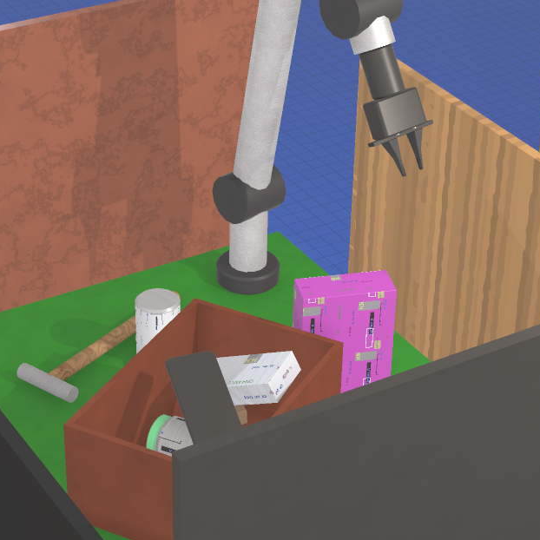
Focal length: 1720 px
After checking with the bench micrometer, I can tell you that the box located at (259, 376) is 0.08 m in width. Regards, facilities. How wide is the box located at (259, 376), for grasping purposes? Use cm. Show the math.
Actual size ≈ 8.0 cm (from the question)
So the width is 8.0 cm.
